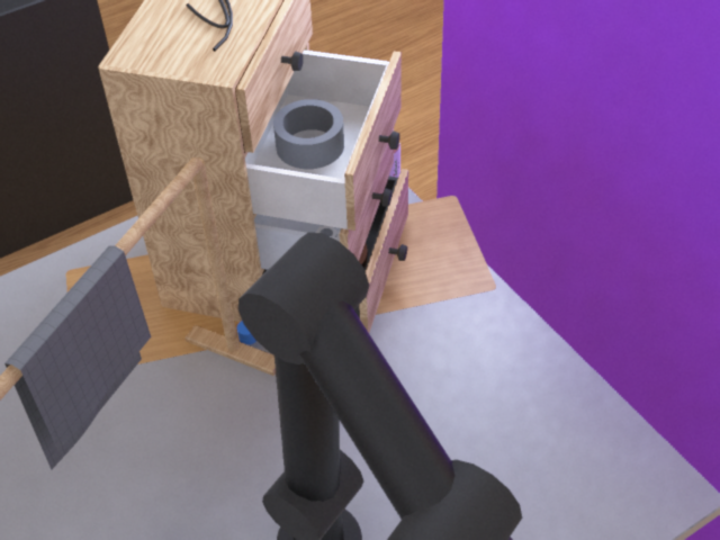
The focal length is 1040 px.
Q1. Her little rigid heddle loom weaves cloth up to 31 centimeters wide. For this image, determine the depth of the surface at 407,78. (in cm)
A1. 334 centimeters.

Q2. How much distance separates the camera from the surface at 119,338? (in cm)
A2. 126 centimeters.

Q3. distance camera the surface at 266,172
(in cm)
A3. 141 centimeters.

